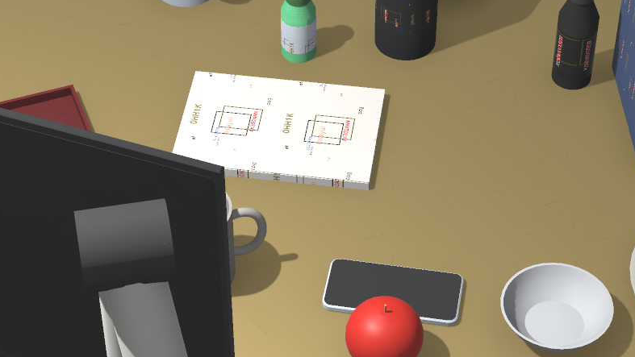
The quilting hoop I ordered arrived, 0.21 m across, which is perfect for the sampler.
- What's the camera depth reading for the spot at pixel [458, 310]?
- 1.94 m
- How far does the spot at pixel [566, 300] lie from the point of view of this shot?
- 1.95 m
